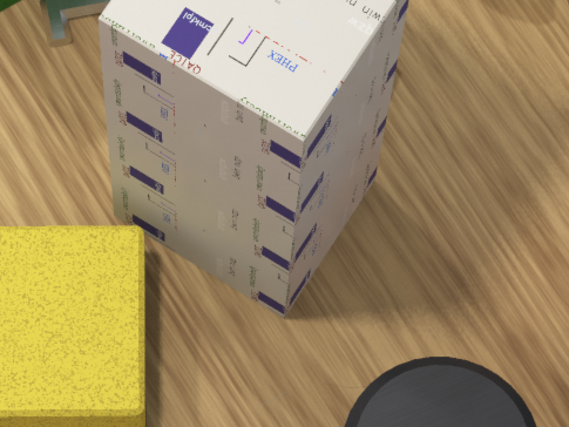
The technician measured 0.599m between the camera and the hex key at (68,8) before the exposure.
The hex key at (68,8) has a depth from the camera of 0.599m.
